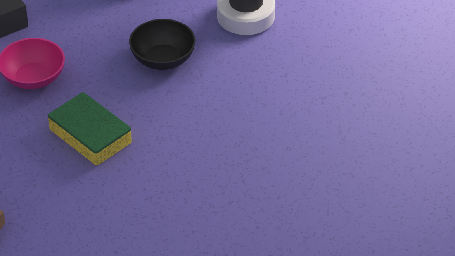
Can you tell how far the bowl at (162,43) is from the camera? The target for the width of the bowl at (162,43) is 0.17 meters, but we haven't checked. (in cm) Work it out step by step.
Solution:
True size ≈ 10.3 cm
Edge pixels: (130, 46), (195, 42)
Size in the image = √((195 - 130)² + (46 - 42)²) = 65 px
Focal length ≈ 1500 px
Distance from the camera = focal length · true size / size in the image = 1500 · 10.3 / 65 = 237.7 cm
